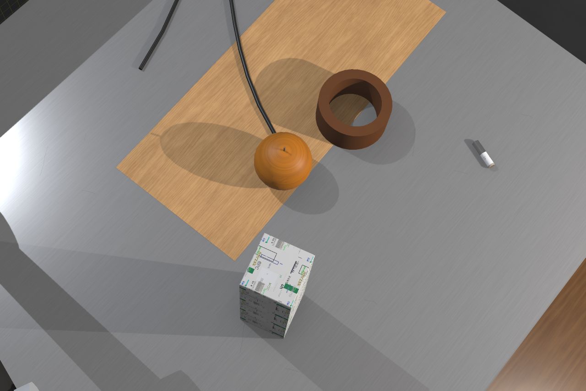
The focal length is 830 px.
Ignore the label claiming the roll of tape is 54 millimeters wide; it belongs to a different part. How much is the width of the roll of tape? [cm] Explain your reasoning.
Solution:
Depth ≈ 117.3 cm
Edges: (318, 97), (388, 121)
Size in pixels = √((388 - 318)² + (121 - 97)²) = 74 px
Physical size = depth × size in pixels / focal length = 117.3 × 74 / 830 = 10.5 cm
